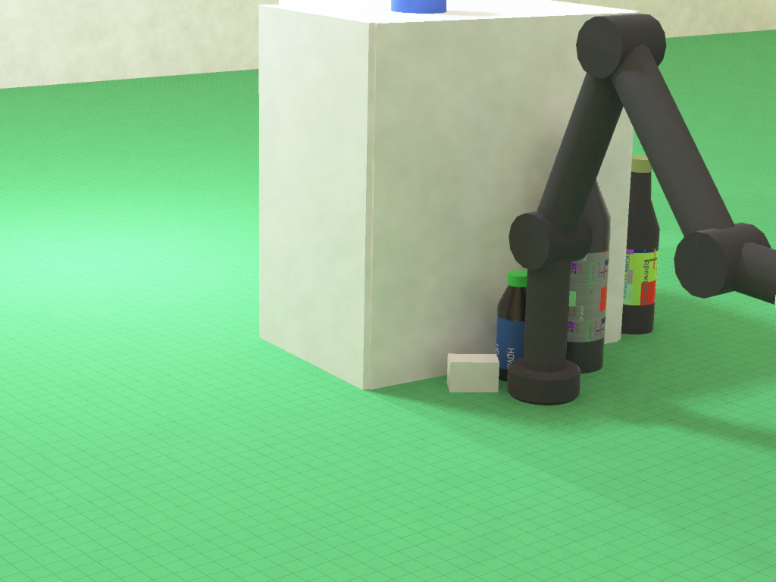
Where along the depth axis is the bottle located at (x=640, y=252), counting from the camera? approx. 6.7 ft
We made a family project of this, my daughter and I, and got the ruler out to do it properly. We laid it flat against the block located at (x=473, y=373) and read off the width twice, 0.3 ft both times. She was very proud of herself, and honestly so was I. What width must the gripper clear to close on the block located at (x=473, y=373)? 0.3 ft
